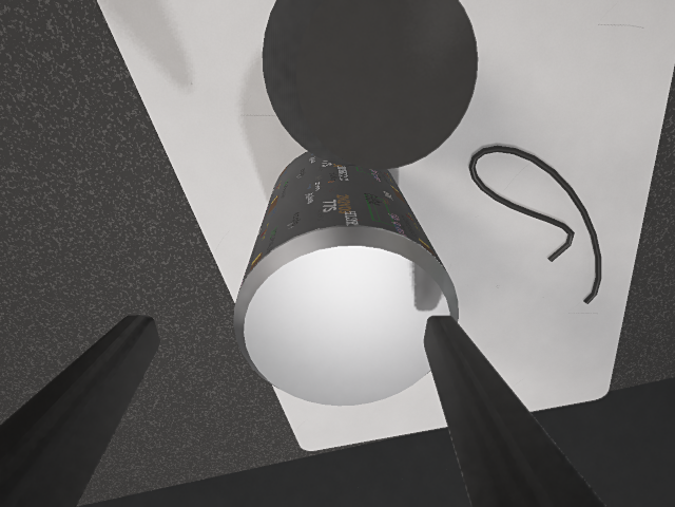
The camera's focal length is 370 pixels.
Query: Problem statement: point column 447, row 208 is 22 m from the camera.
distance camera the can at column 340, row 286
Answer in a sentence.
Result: It's about 11 cm away.
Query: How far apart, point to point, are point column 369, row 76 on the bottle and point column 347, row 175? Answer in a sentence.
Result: I'd say 8 cm.
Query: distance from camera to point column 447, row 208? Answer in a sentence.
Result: That 22 m doesn't fit this picture. I'd estimate 22 cm.
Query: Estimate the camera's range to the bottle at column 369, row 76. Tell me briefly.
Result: About 6 cm.
